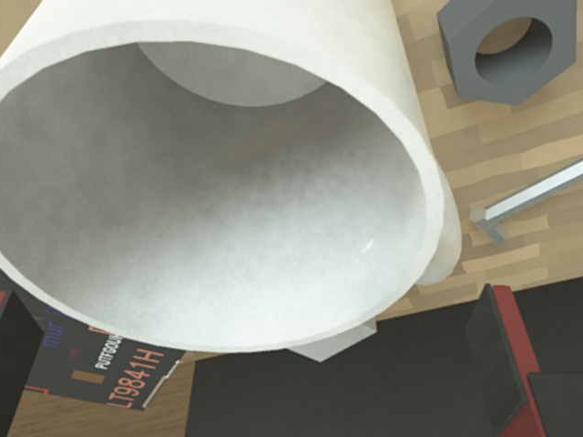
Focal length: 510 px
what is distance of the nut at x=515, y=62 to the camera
approximately 18 cm
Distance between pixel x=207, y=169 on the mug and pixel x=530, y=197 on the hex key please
approximately 15 cm
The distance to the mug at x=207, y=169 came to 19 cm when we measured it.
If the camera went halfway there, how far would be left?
9.5 cm
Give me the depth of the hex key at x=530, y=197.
approximately 25.4 cm
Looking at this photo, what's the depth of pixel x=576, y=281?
approximately 65.3 cm
